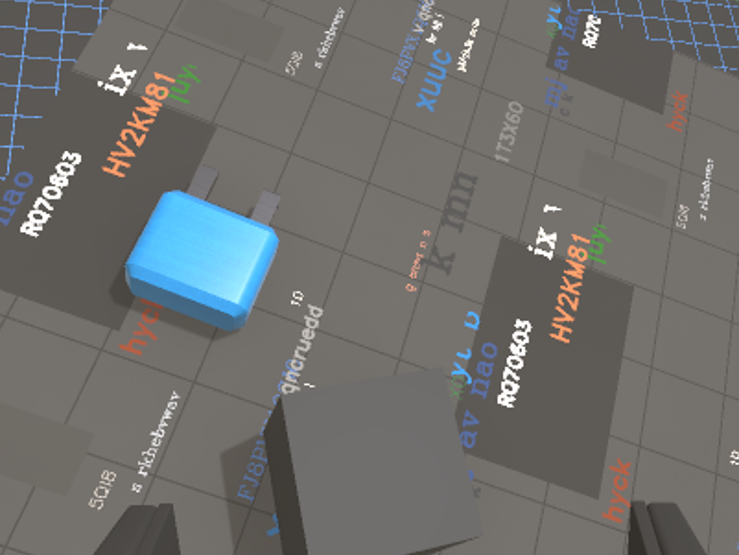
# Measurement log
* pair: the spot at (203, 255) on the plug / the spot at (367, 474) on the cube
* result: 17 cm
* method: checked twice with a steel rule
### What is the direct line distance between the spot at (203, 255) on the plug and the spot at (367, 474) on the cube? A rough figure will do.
That's given as 17 cm.

